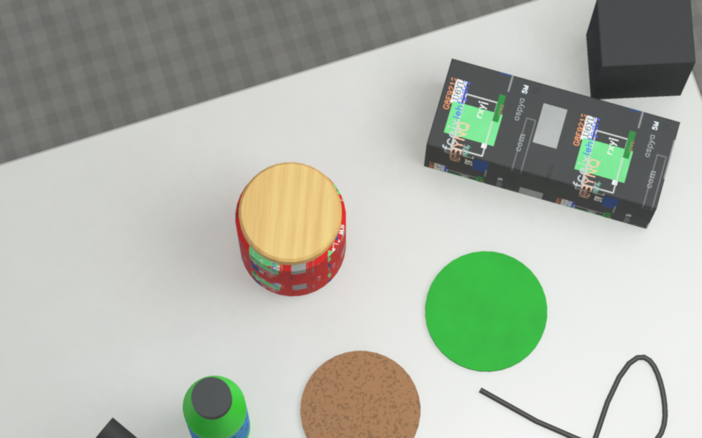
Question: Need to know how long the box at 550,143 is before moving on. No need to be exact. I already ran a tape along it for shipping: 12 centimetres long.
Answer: 12 centimetres

